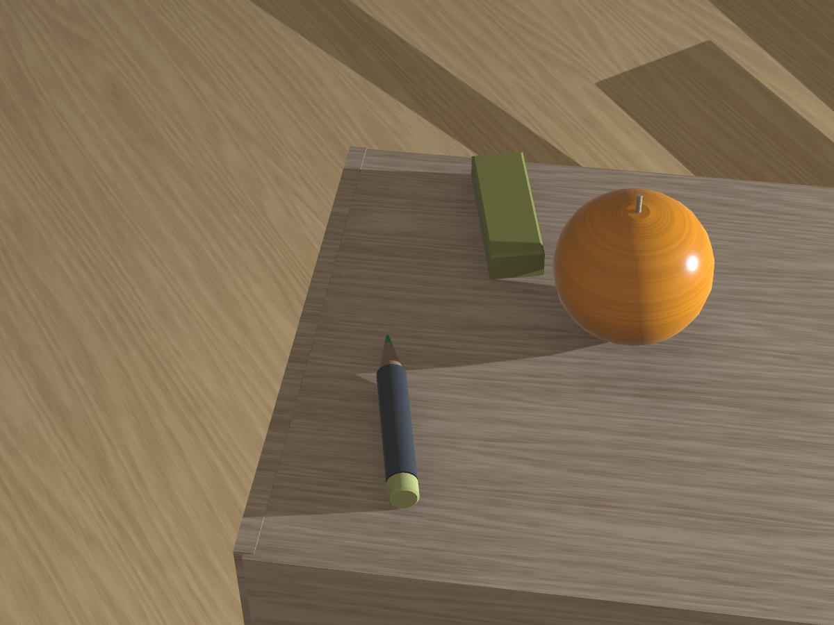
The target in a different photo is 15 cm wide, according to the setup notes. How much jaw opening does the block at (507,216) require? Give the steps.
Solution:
Distance from the camera ~ 88.2 cm
Endpoints: (479, 220), (535, 210)
Apparent size = sqrt((535 - 479)**2 + (220 - 210)**2) = 57 px
Focal length ~ 1710 px
Actual size = distance from the camera * apparent size / focal length = 88.2 * 57 / 1710 = 2.9 cm
